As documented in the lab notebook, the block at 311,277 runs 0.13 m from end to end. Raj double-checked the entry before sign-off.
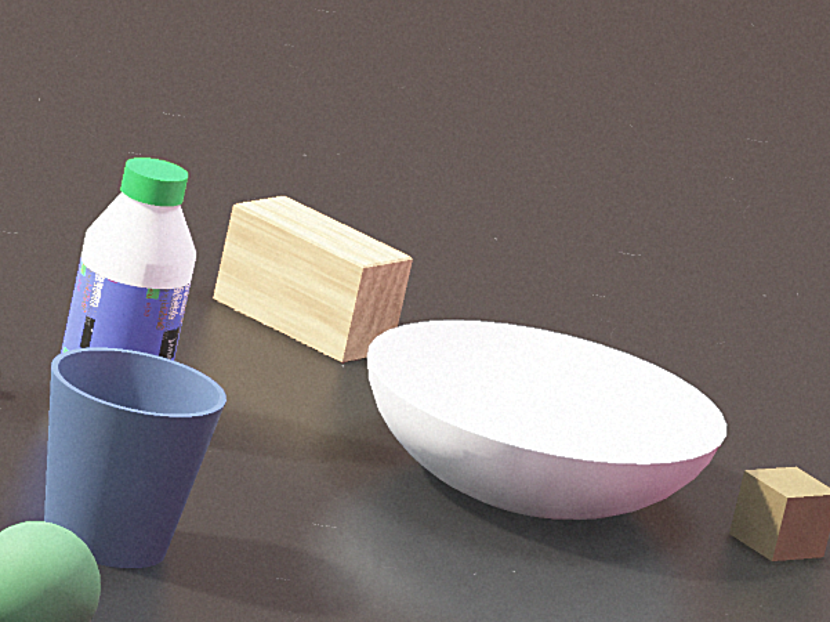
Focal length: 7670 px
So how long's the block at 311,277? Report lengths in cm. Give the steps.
Real size = 13.0 cm (from the question)
Answer: 13.0 cm
